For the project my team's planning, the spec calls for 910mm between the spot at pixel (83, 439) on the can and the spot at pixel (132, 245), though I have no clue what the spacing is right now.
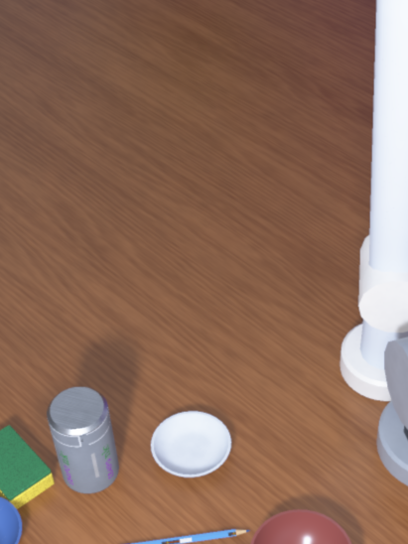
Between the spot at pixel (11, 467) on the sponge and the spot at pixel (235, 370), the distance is 304mm.
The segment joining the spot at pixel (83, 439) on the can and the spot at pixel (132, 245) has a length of 429mm.
